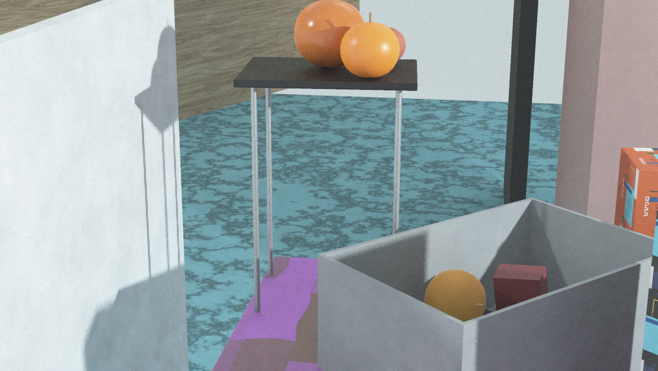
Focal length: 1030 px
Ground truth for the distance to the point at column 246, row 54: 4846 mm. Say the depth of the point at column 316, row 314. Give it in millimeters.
1013 mm
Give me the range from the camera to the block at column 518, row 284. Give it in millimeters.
900 mm
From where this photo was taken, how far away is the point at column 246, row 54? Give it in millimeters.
4846 mm
